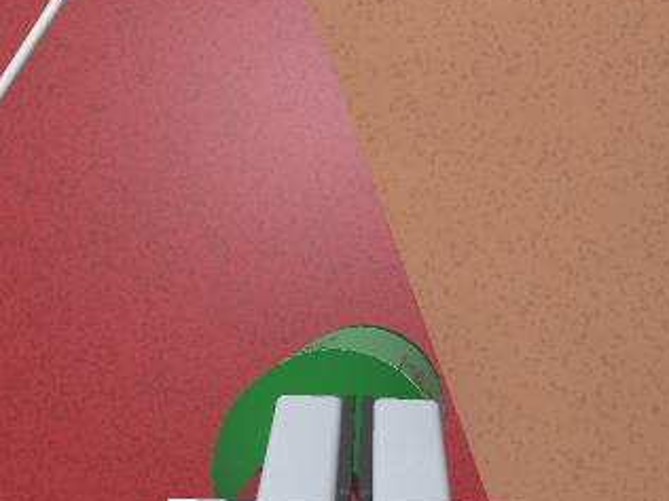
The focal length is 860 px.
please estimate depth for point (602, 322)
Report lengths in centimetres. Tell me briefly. Point (602, 322) sits 34.9 centimeters from the camera.
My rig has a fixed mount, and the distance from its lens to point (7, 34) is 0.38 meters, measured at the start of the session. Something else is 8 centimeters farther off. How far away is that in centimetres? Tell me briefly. That comes to 46 centimeters.
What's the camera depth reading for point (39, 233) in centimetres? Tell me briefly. Along the camera's viewing axis, point (39, 233) is 37.7 centimeters out.
